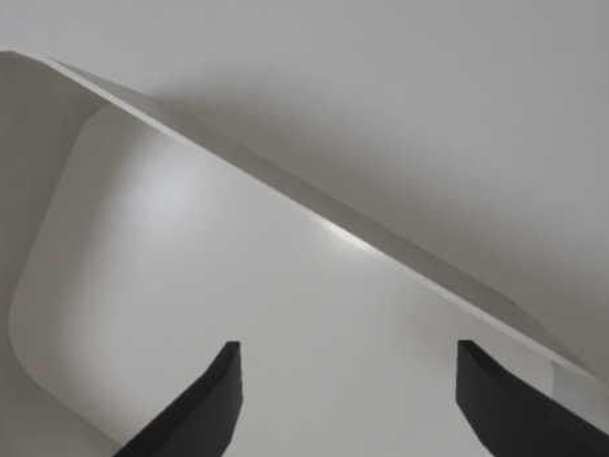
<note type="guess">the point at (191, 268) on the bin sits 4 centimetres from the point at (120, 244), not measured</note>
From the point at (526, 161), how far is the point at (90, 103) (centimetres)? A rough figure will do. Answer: 22
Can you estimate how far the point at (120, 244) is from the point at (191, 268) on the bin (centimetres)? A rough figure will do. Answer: 5
